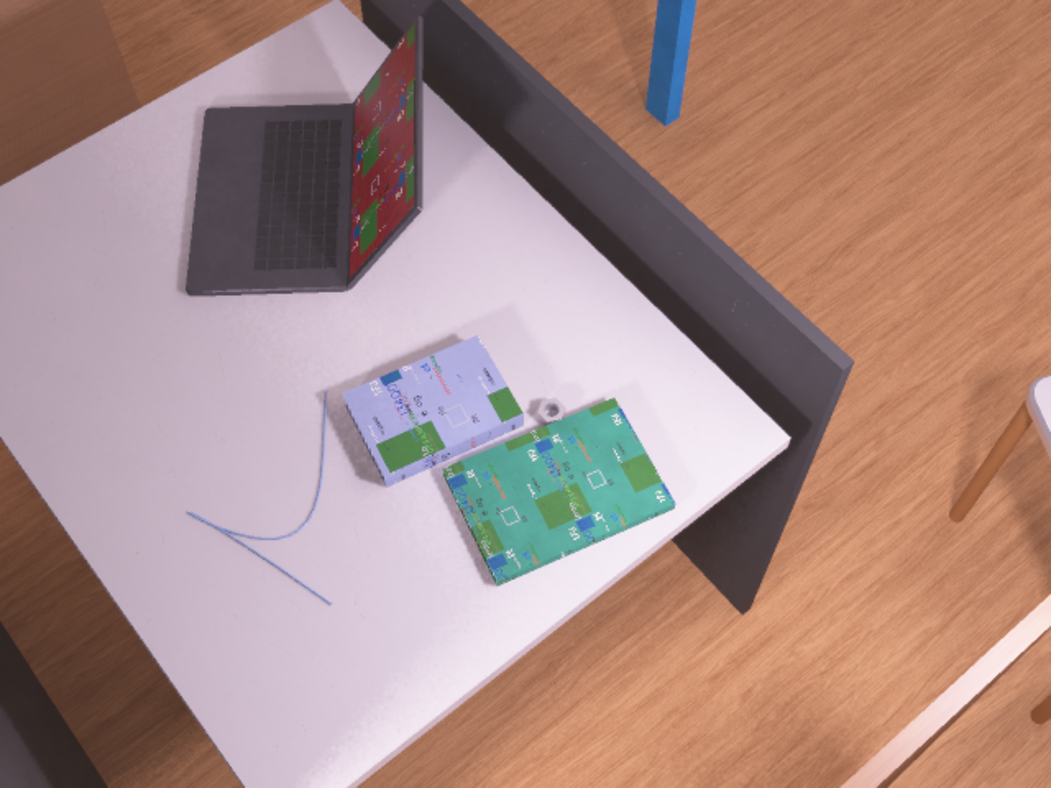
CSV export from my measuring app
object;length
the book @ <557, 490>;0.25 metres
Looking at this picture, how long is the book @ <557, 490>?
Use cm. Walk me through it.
Physical span = 25.0 cm (from the question)
So the length is 25.0 cm.
